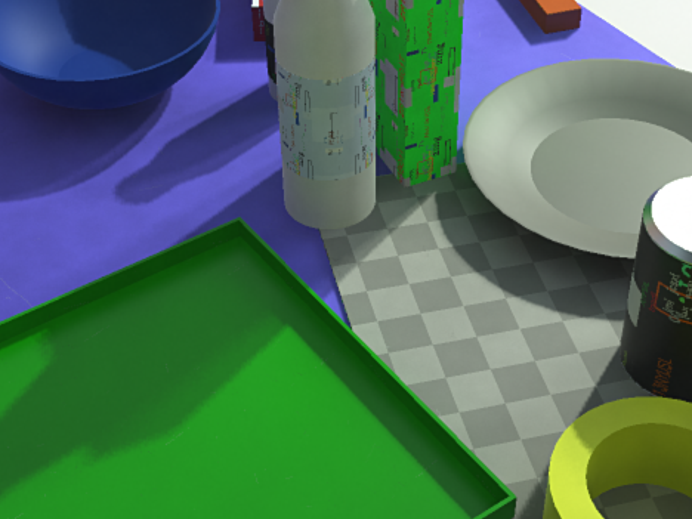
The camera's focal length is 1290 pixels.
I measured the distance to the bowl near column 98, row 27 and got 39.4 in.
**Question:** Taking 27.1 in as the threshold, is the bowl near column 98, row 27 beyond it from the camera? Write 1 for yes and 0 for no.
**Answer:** 1

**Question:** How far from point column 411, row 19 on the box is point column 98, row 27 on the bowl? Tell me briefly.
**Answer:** 12.8 in

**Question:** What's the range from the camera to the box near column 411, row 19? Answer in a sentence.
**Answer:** It's 30.5 in away.

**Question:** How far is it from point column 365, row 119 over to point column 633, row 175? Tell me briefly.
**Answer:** 7.8 in

